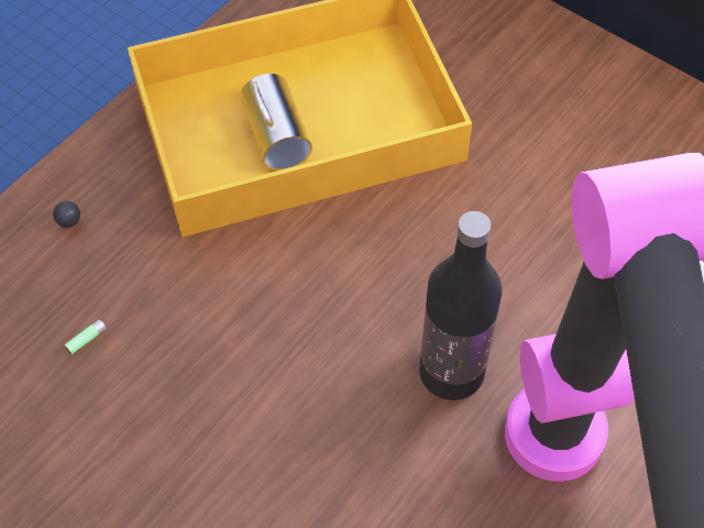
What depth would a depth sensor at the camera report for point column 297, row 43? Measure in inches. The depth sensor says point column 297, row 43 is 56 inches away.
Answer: 56
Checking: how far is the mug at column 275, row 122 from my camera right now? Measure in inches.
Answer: 50.8
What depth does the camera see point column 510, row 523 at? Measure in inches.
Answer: 43.5
